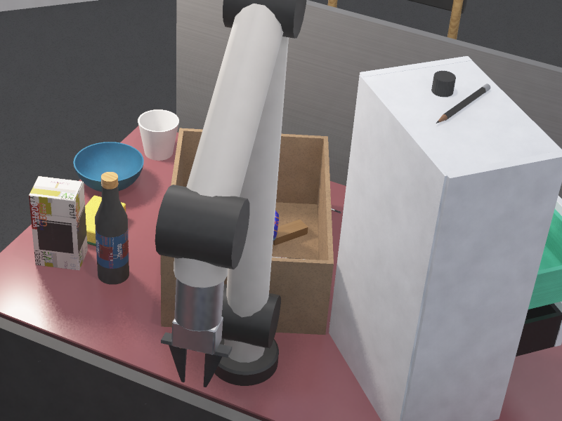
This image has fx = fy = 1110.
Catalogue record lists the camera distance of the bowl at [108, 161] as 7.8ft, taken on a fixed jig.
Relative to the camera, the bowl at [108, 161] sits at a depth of 7.8ft.
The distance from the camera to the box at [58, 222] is 6.7ft.
